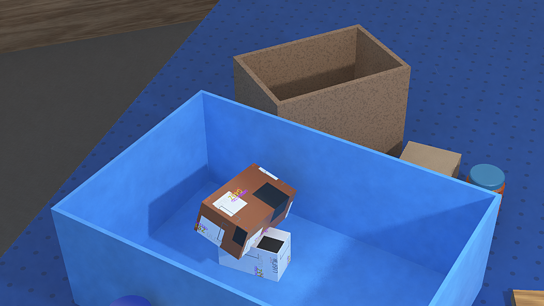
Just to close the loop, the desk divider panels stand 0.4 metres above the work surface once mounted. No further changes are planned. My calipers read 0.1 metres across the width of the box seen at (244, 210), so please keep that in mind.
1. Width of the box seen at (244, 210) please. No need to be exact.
0.1 metres
